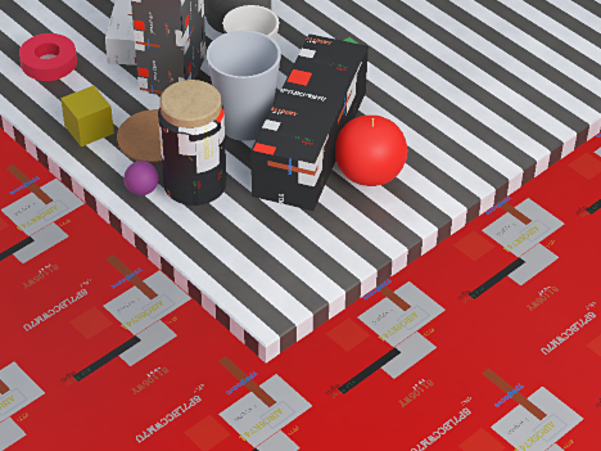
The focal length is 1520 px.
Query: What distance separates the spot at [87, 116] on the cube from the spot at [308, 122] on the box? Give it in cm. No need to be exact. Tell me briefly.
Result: About 26 cm.
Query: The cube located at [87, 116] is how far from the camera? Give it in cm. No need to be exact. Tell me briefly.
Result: 178 cm, roughly.
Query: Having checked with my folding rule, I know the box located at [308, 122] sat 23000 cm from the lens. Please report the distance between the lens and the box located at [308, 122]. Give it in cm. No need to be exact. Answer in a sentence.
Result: I think there's been a mix-up: it looks like 172 cm, not 23000 cm.
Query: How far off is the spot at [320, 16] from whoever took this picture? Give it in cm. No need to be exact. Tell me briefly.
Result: About 198 cm from the camera.
